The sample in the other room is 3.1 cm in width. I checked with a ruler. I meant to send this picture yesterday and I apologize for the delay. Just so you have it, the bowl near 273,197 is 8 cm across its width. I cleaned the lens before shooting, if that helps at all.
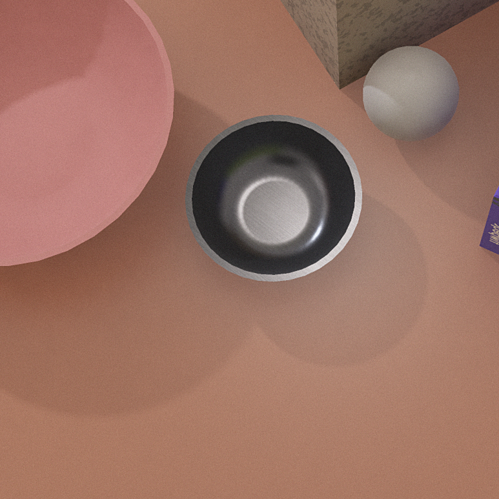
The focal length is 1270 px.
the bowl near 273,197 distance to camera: 60 cm.
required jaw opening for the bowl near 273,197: 8 cm.
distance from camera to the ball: 57 cm.
